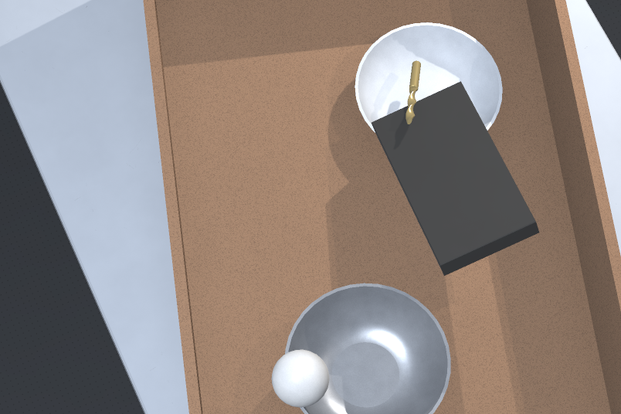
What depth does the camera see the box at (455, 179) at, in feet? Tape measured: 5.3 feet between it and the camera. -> 5.3 feet.
